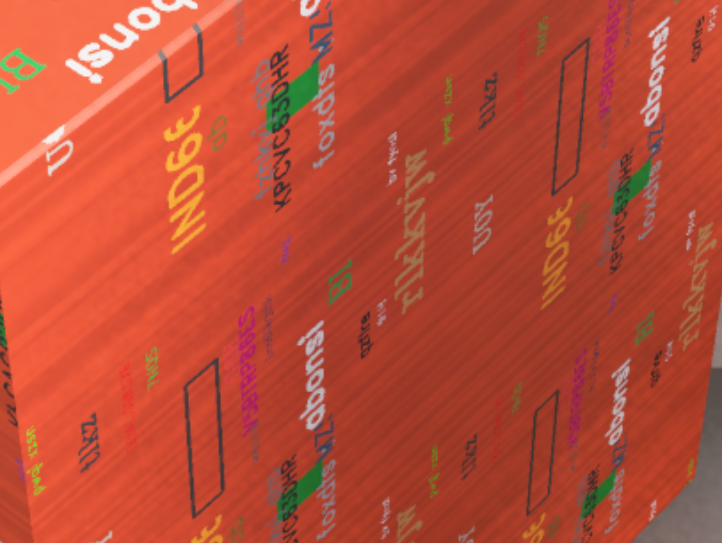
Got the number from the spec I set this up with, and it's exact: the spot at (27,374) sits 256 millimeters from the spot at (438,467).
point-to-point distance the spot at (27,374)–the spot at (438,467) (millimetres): 256
